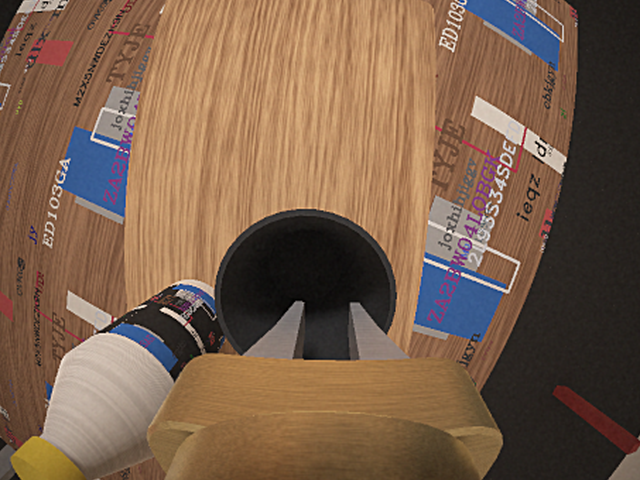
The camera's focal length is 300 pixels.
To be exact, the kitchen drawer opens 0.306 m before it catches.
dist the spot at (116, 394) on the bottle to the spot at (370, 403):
0.098 m
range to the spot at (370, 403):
0.06 m
